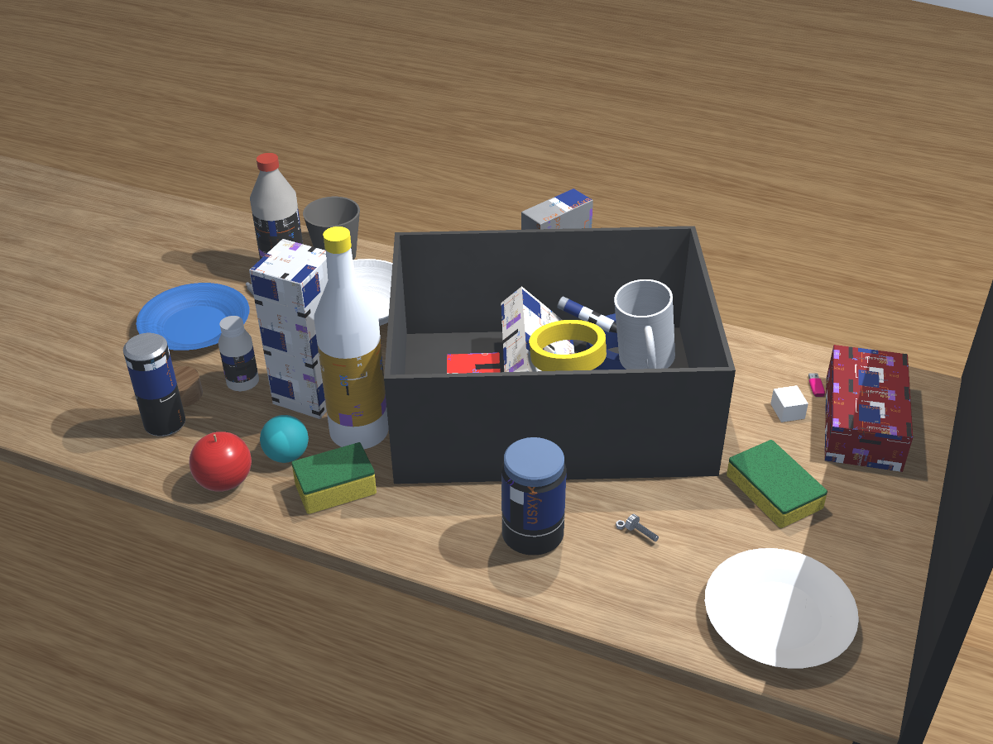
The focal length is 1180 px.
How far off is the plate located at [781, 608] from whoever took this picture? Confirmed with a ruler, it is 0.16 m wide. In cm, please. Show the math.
Real span ≈ 16.0 cm (your figure)
Edges: (706, 589), (856, 627)
Apparent span = √((856 - 706)² + (627 - 589)²) = 155 px
Distance = focal length · real span / apparent span = 1180 · 16.0 / 155 = 121.8 cm
